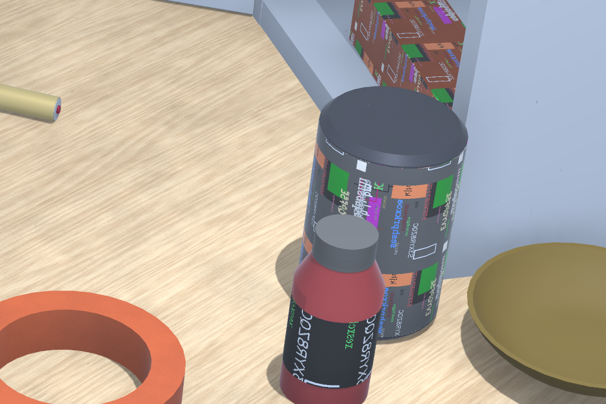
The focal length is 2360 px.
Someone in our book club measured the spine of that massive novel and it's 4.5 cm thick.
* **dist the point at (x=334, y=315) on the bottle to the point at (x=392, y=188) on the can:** 7.4 cm.
